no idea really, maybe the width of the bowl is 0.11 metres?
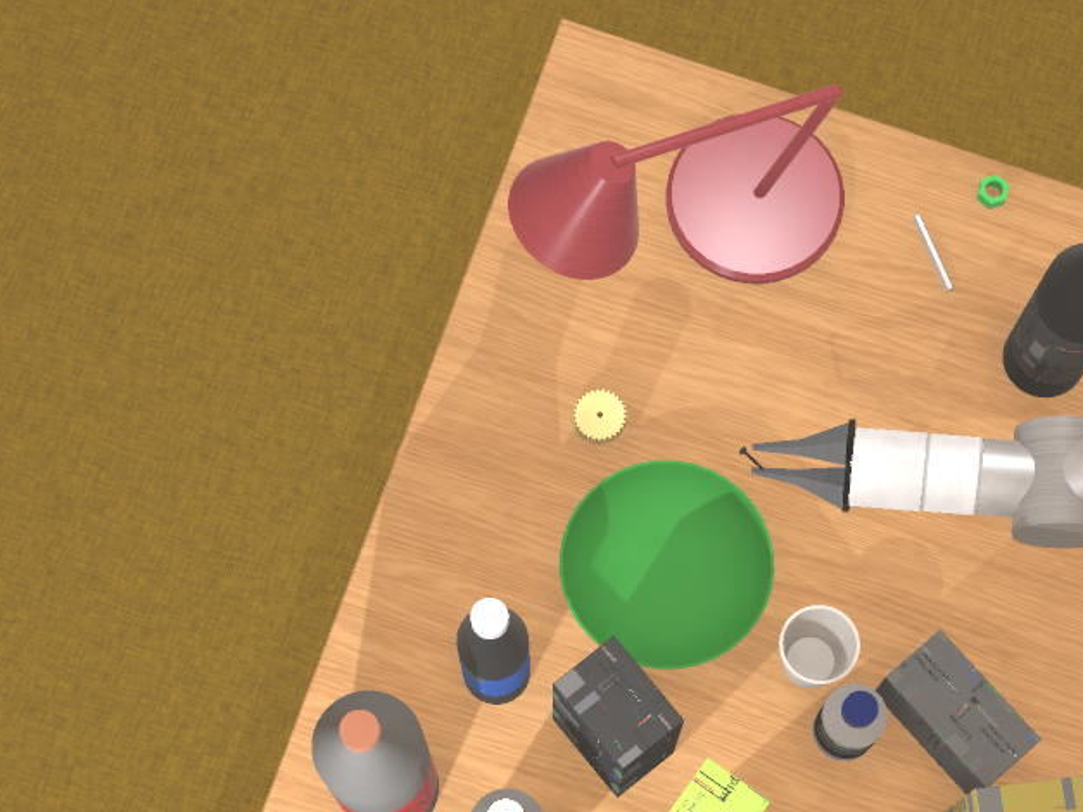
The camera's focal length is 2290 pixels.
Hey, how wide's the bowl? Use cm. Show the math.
Distance from the camera: about 201.1 cm
Endpoints: (560, 564), (772, 564)
Apparent size = 772 - 560 = 212 px
True size = distance from the camera * apparent size / focal length = 201.1 * 212 / 2290 = 18.6 cm
